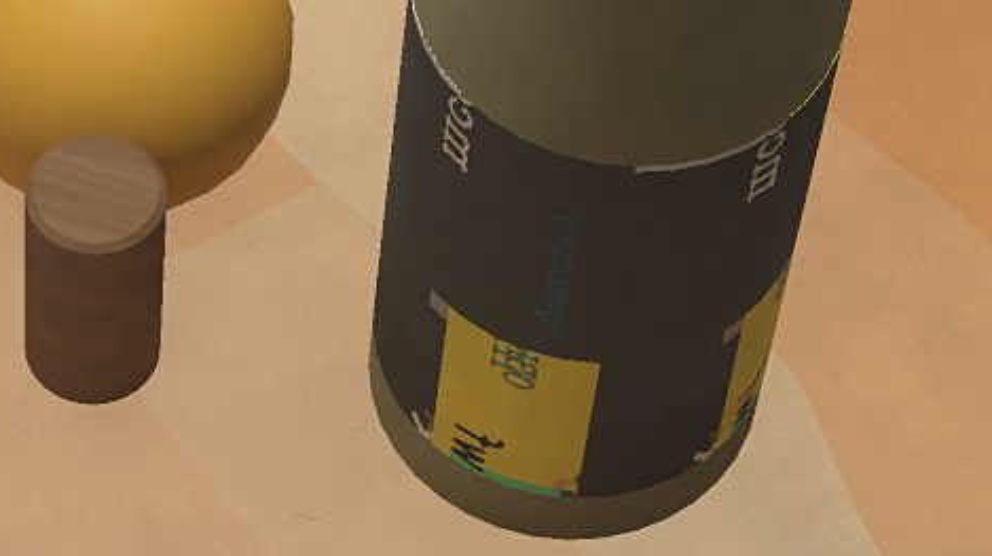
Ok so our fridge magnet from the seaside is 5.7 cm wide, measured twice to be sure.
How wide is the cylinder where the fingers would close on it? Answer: 2.3 cm
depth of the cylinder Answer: 92.4 cm
